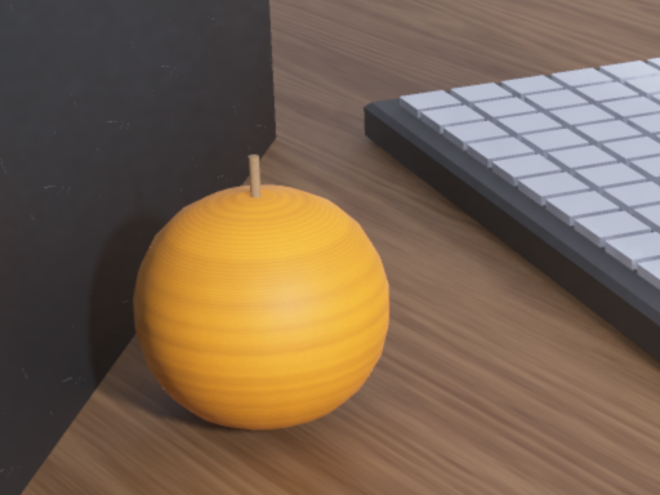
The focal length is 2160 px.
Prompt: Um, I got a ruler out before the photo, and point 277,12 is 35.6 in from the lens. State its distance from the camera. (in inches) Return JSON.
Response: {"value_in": 35.6}

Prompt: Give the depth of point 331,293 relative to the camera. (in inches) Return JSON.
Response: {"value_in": 19.9}

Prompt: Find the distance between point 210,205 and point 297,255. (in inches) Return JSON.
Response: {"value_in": 1.1}

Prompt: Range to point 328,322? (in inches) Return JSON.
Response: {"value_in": 19.9}

